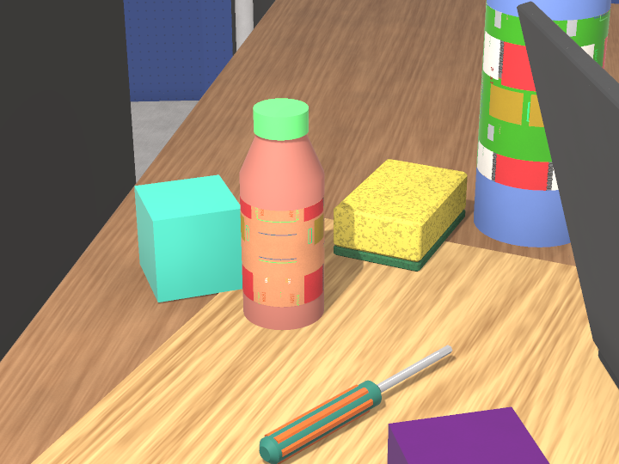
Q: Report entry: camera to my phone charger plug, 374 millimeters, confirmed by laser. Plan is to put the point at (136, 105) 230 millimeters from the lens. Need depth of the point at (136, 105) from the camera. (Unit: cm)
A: 372.5
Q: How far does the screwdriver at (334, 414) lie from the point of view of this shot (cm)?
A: 60.5
